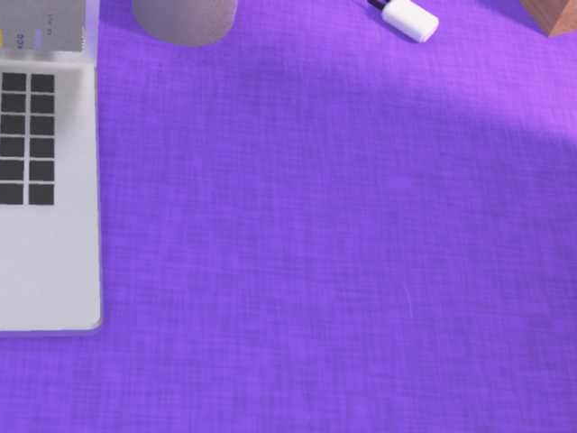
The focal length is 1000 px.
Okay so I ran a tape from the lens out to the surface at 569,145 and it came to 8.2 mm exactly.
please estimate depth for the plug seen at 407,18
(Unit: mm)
about 803 mm
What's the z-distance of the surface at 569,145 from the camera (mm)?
It looks closer to 780 mm, so I'd double-check that 8.2 mm.
